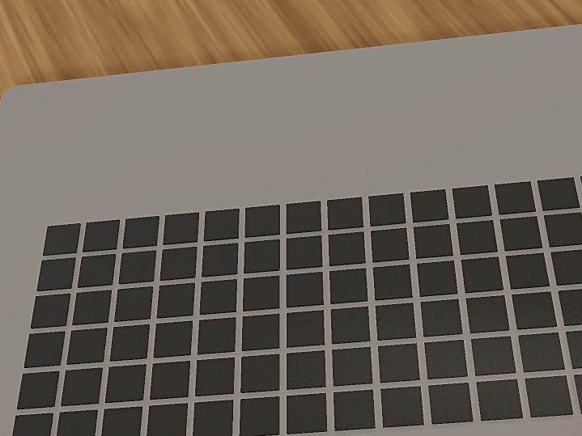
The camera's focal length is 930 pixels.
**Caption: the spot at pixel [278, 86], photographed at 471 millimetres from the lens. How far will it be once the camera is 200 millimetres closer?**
271 millimetres

